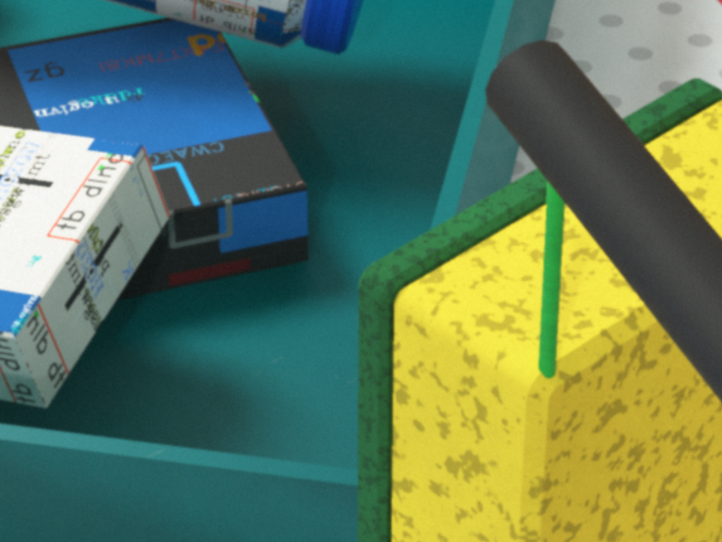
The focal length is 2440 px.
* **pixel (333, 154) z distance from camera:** 798 millimetres.
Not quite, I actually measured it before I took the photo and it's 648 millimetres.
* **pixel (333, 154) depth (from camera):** 648 millimetres.
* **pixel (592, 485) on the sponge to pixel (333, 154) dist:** 384 millimetres.
